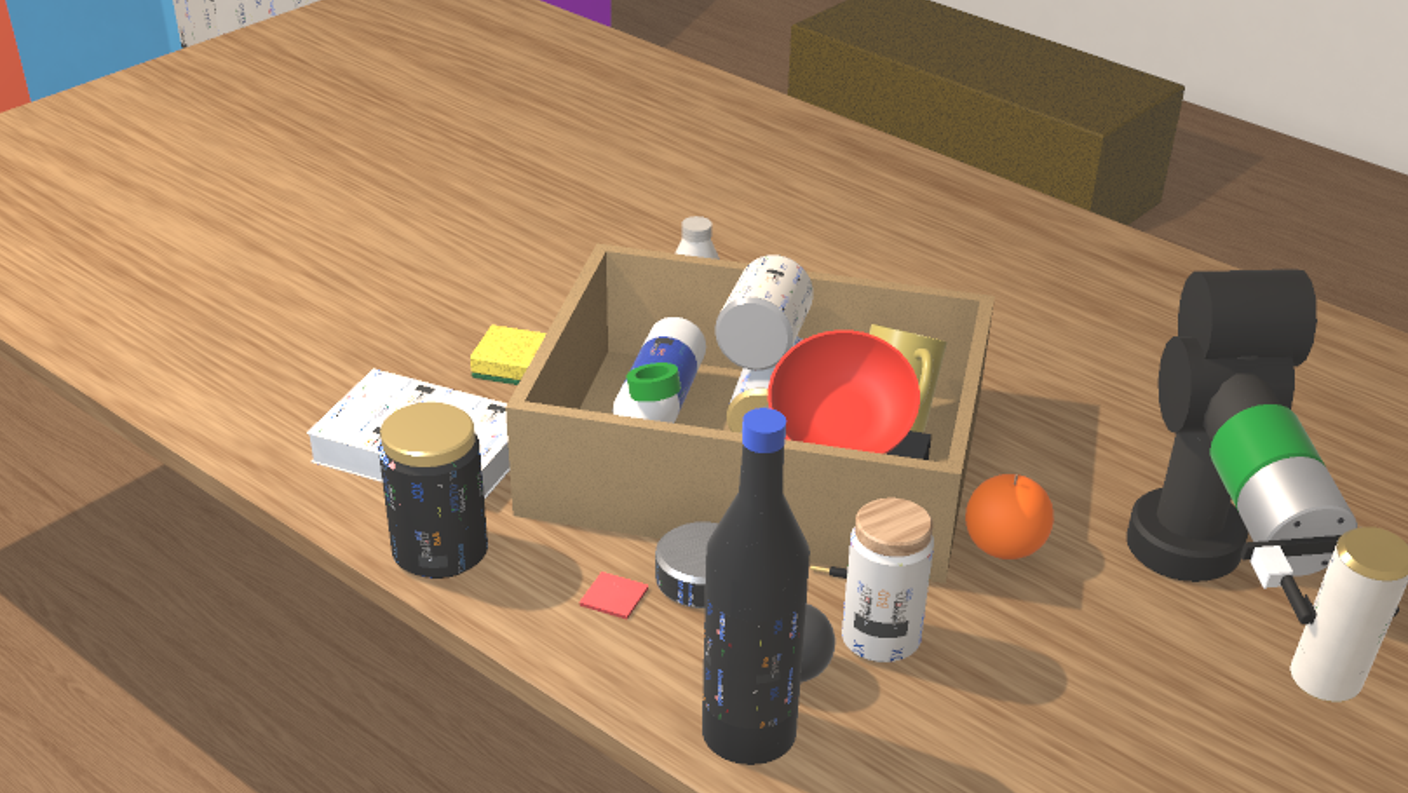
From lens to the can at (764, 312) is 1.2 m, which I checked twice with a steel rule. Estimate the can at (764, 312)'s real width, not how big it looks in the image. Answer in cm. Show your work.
Depth = 120.0 cm (as stated)
Endpoints: (731, 295), (799, 330)
Span in the image = sqrt((799 - 731)^2 + (330 - 295)^2) = 76 px
Focal length ≈ 1720 px
Physical span = depth * span in the image / focal length = 120.0 * 76 / 1720 = 5.3 cm
